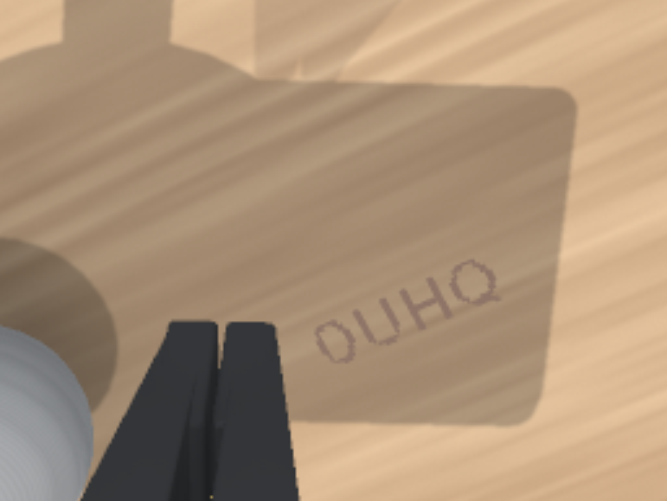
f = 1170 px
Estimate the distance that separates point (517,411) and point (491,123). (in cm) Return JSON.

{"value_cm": 6.2}

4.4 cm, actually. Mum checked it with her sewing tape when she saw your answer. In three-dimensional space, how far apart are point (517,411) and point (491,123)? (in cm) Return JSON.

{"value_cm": 4.4}

